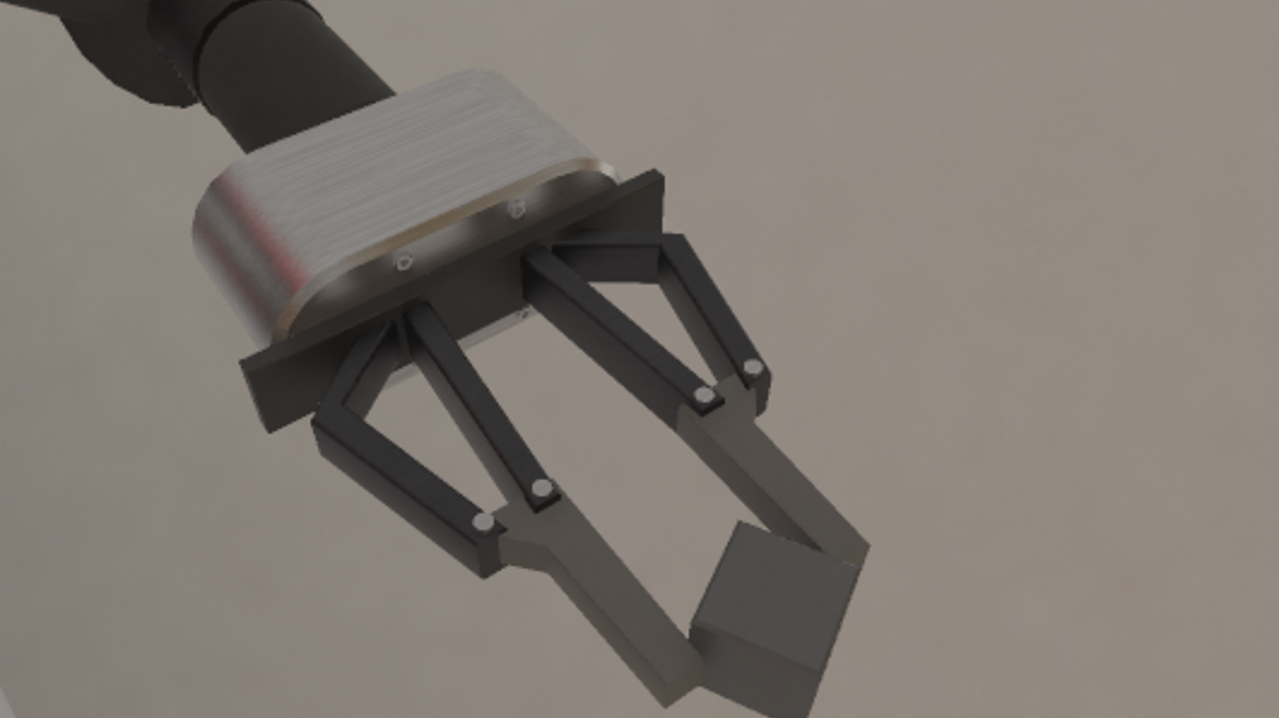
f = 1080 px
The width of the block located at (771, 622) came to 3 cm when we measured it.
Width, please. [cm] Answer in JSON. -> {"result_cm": 3}
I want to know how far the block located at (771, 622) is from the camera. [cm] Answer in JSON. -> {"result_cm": 24}
